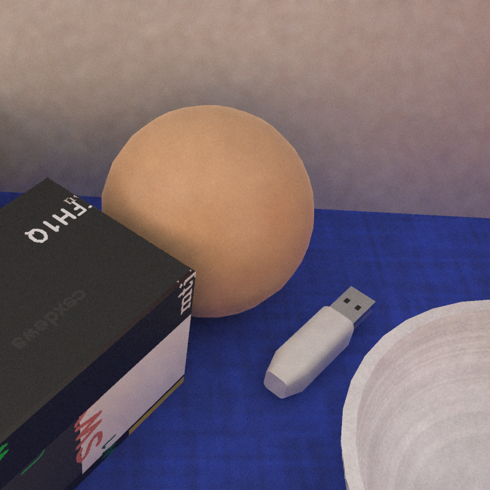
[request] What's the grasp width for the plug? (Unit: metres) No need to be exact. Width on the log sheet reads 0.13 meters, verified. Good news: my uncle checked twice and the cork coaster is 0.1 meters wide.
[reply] It looks closer to 0.01 meters, so I'd double-check that 0.13 meters.
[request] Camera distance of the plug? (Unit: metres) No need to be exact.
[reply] 0.2 meters
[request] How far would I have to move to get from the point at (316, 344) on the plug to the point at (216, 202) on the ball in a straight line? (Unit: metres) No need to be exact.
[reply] 0.05 meters
